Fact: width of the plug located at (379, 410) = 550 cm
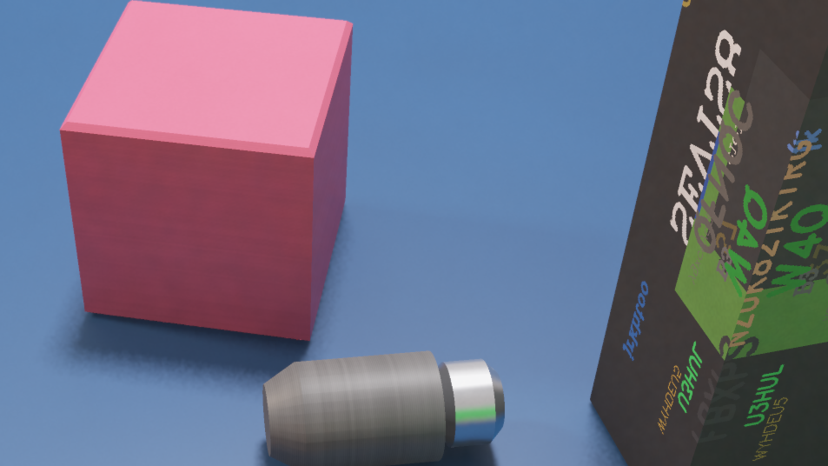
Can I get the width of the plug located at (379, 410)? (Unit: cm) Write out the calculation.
550 cm can't be right, so I'll go by the picture.
Depth ≈ 27.5 cm
Edges: (379, 354), (388, 464)
Apparent size = sqrt((388 - 379)^2 + (464 - 354)^2) = 110 px
Focal length ≈ 1310 px
True size = depth * apparent size / focal length = 27.5 * 110 / 1310 = 2.3 cm
